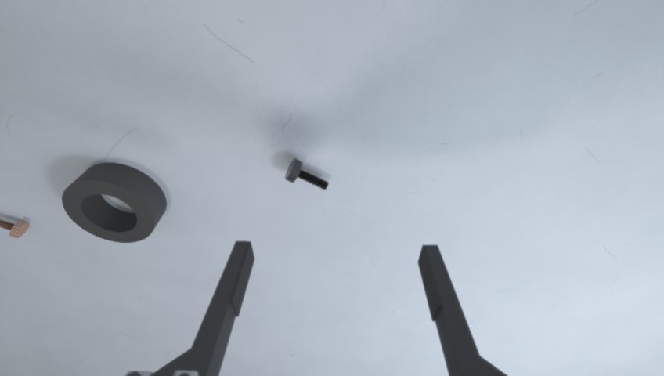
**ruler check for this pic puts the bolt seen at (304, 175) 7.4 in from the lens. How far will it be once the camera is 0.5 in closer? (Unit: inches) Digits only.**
6.9

